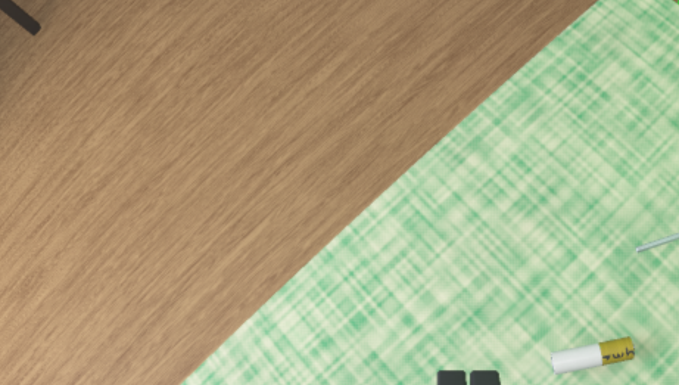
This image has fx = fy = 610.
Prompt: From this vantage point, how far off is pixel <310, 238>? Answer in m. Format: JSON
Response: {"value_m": 1.317}

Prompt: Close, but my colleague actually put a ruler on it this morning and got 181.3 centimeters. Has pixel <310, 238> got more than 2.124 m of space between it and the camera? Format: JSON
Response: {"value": false}

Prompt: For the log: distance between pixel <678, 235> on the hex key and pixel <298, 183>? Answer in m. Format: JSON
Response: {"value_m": 1.476}

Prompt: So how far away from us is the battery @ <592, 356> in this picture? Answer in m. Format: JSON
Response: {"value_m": 0.447}

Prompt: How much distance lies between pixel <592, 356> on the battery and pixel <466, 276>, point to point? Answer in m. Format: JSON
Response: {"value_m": 0.131}

